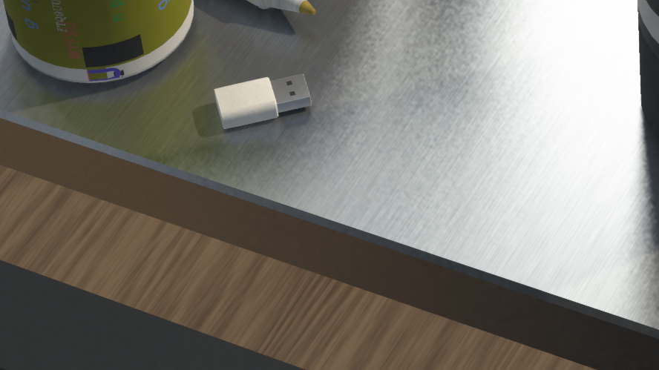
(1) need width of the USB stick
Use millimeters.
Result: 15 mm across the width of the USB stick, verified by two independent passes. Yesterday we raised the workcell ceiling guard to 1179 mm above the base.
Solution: 15
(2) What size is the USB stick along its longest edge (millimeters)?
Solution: 31
